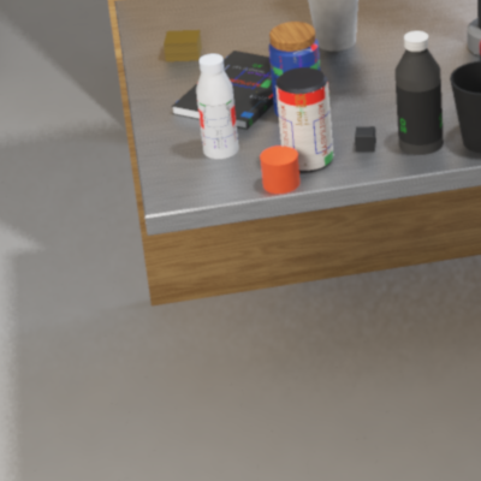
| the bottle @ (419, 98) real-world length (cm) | 17 |
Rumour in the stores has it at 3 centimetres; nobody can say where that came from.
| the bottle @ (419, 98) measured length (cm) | 17 |
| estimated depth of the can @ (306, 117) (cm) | 218 |
